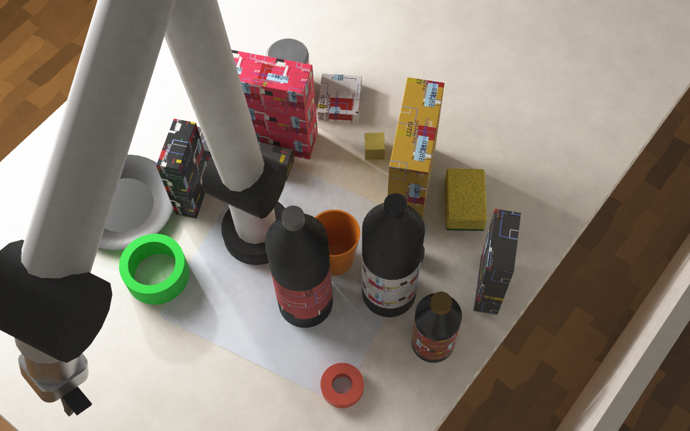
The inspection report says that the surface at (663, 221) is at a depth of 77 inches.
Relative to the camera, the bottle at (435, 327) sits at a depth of 40.4 inches.
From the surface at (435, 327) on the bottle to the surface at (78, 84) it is 20.4 inches.
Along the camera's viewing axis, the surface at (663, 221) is 77 inches out.
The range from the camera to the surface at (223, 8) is 54 inches.
